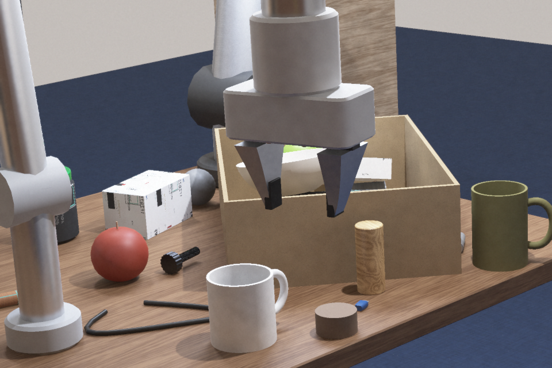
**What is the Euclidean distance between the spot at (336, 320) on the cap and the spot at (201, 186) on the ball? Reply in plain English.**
The straight-line distance between the spot at (336, 320) on the cap and the spot at (201, 186) on the ball is 1.9 feet.

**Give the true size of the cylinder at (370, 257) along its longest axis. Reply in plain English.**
The span of the cylinder at (370, 257) along its longest direction is 0.3 feet.

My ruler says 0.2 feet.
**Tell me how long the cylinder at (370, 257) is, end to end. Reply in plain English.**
Along its longest axis, the cylinder at (370, 257) measures 0.2 feet.

